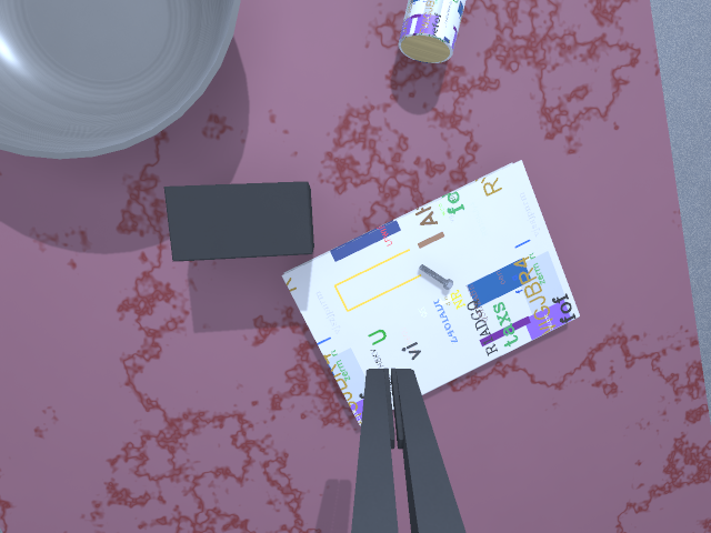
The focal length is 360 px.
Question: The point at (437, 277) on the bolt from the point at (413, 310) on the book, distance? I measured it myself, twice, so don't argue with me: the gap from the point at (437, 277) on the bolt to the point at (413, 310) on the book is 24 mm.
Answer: 24 mm

